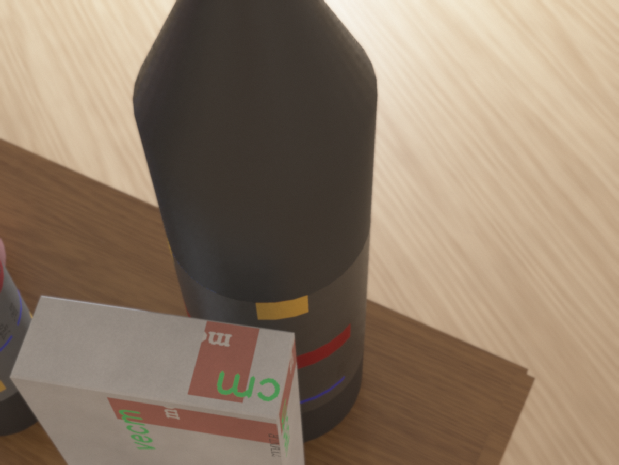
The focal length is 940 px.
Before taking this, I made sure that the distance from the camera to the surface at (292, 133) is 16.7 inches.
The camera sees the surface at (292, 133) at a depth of 16.7 inches.
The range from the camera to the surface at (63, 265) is 31.2 inches.
